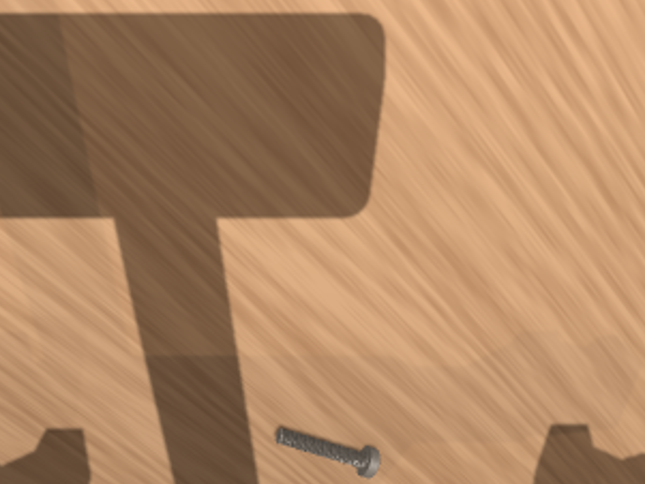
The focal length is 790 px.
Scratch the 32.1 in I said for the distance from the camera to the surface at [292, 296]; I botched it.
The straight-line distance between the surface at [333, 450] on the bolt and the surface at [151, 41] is 4.1 in.
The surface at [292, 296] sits 6.6 in from the camera.
